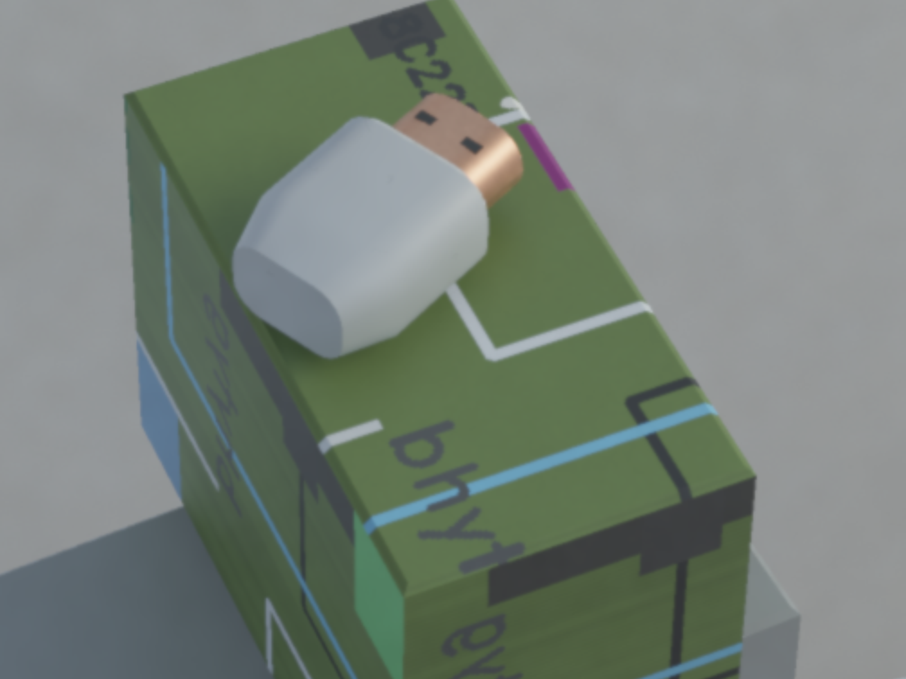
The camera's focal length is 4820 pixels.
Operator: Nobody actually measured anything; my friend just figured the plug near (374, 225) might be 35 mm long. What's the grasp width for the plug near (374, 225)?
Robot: approximately 17 mm
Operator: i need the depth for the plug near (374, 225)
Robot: approximately 432 mm
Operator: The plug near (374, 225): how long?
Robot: approximately 28 mm
